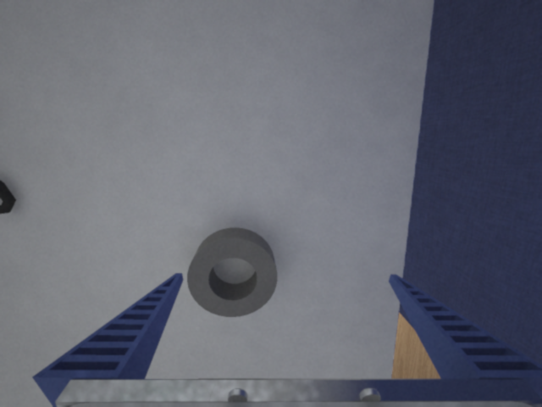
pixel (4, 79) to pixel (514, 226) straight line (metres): 0.35
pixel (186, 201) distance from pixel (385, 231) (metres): 0.15
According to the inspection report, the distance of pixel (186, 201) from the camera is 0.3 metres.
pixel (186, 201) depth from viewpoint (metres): 0.3
